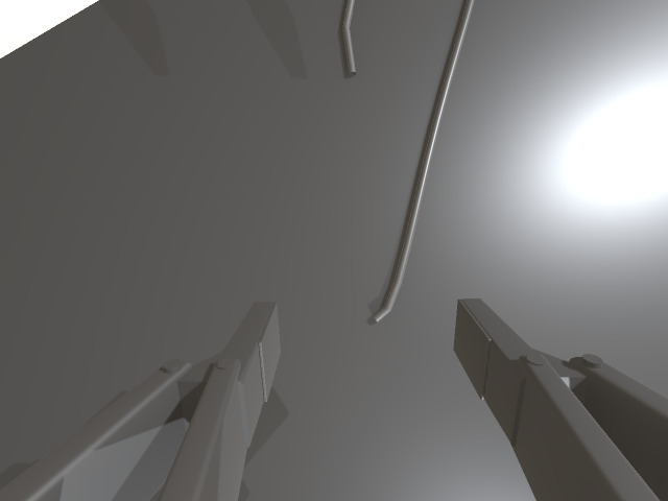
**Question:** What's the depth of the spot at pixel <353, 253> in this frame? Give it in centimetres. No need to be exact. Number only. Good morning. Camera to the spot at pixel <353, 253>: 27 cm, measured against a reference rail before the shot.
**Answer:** 27

